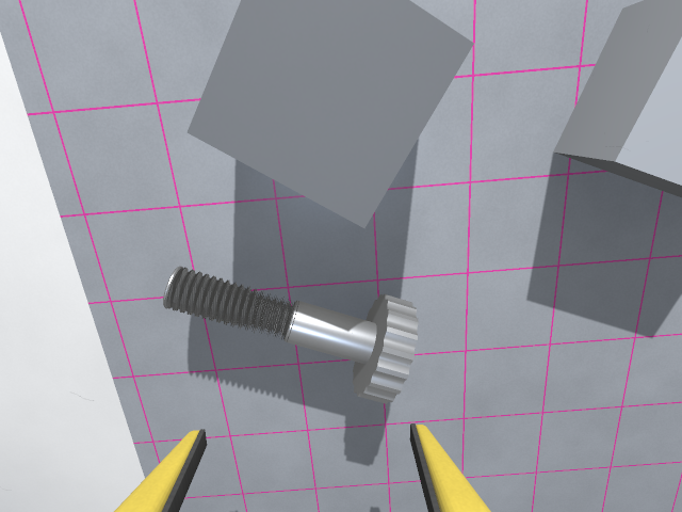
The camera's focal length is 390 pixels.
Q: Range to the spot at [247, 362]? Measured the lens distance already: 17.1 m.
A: About 17.1 centimeters, going by the photo. Is 17.1 m a typo?
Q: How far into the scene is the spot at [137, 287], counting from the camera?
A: 15.9 centimeters or so.
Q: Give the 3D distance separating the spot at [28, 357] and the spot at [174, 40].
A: Looks like 14.6 centimeters.
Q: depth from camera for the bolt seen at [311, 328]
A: Its depth is about 13.7 centimeters.
